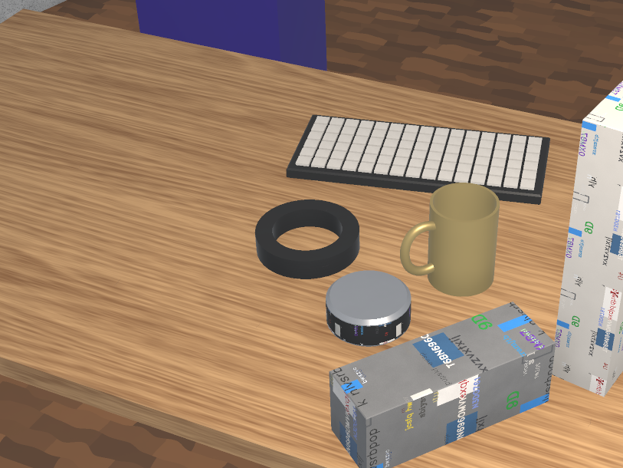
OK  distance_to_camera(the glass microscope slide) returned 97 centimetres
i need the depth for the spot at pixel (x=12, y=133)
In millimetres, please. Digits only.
1459
